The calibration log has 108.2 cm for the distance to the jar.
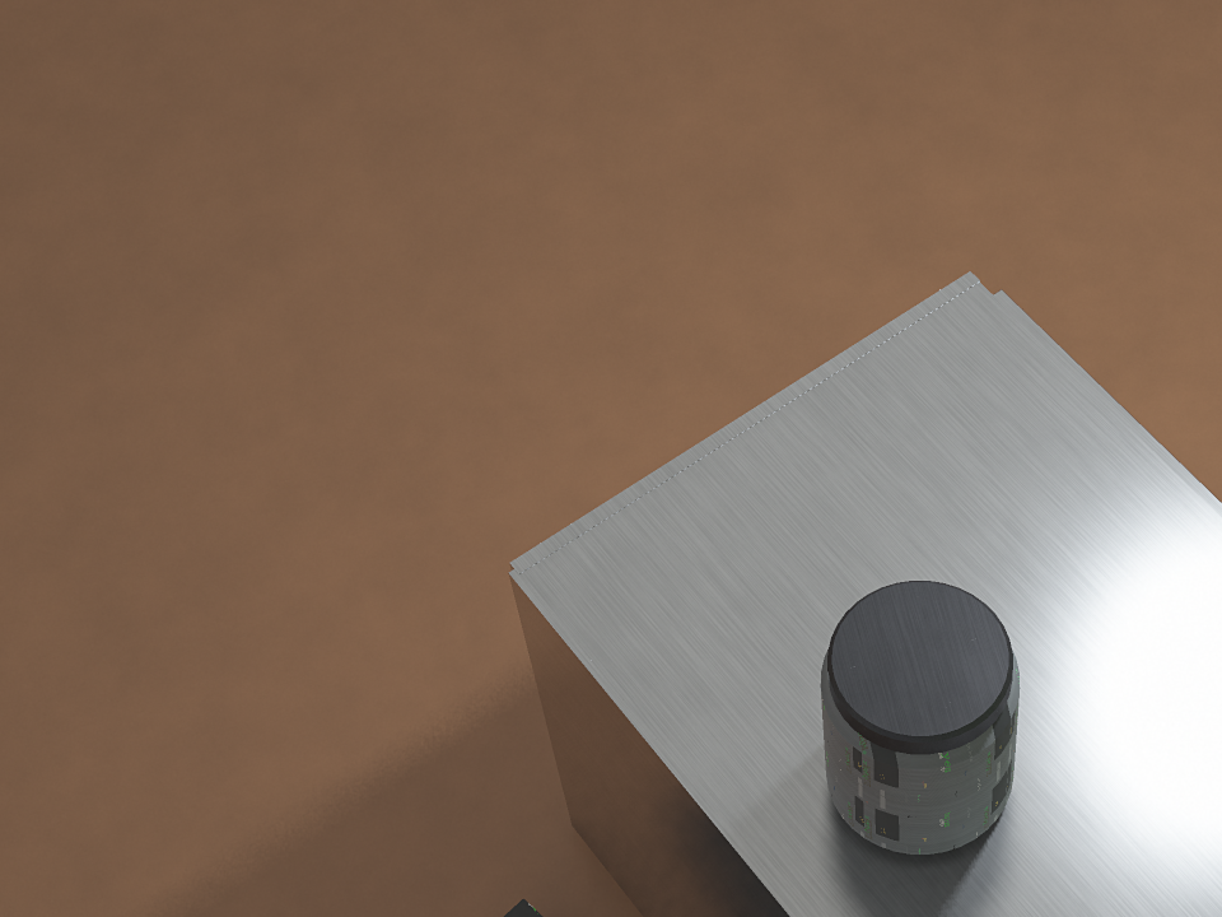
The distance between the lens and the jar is 108.2 cm.
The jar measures 8.4 cm across.
